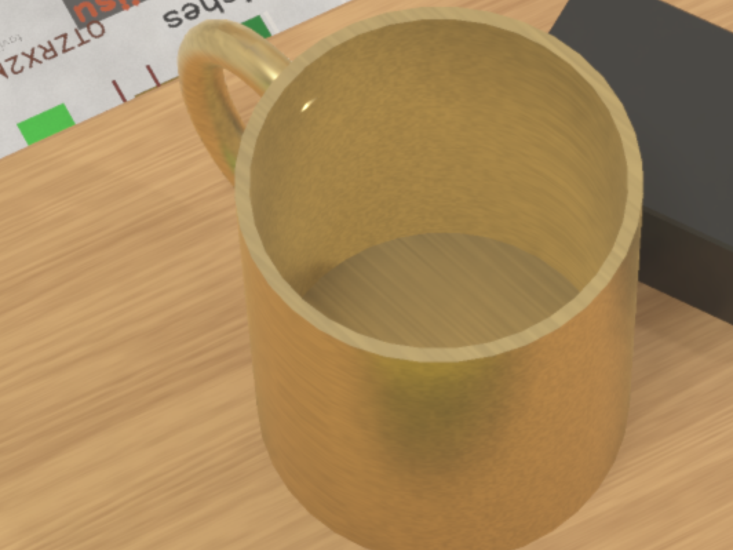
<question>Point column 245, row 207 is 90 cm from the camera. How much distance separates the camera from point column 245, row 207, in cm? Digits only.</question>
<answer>90</answer>
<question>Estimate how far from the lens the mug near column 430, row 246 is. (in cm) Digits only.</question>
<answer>100.3</answer>
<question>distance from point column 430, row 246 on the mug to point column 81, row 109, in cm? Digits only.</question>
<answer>80.4</answer>
